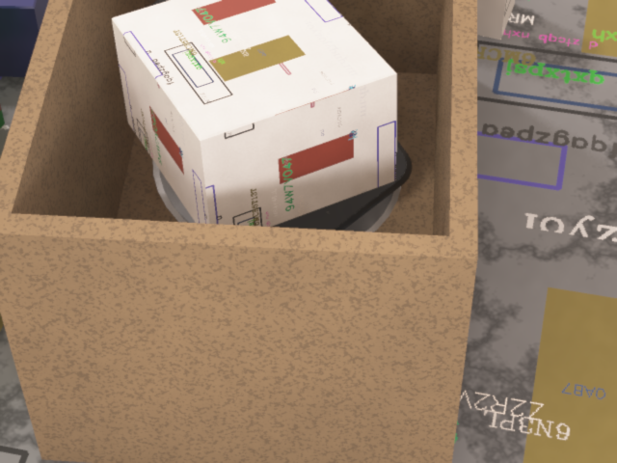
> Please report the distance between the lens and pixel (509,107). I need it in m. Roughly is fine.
approx. 0.86m
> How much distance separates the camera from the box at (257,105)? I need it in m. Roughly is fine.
approx. 0.59m
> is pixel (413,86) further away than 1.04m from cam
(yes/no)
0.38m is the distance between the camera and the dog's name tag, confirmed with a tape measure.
no
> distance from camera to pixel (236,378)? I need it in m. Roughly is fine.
approx. 0.63m
